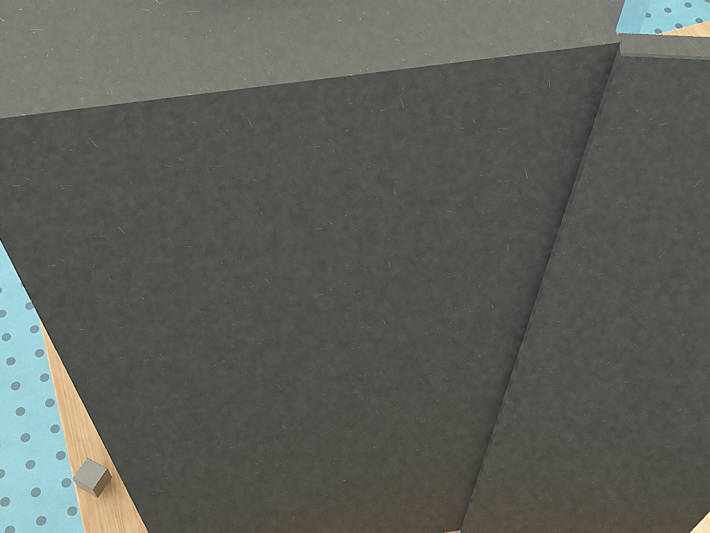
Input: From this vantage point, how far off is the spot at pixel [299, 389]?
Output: 71.5 cm
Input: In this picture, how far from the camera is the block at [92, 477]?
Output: 106.6 cm
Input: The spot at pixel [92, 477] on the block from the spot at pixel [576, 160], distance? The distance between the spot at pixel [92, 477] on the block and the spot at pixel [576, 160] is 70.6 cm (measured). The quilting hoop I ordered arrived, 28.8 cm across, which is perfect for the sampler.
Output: 70.6 cm
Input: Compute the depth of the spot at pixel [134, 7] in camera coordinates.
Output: 47.3 cm
